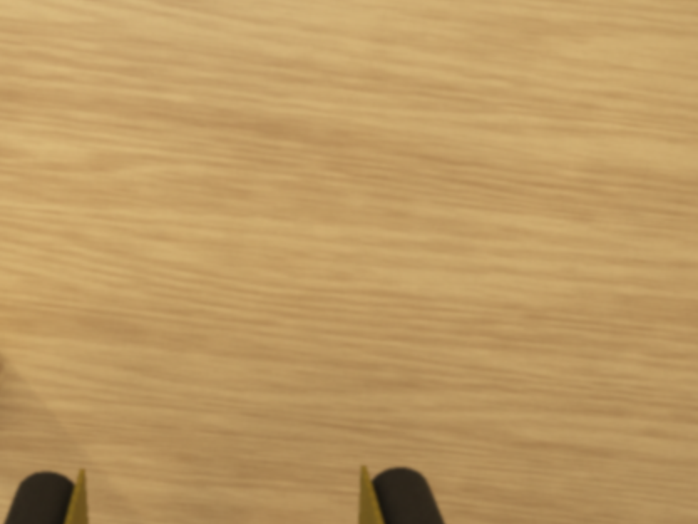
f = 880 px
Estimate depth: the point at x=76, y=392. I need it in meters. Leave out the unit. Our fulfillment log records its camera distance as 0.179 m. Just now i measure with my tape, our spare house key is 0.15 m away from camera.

0.179

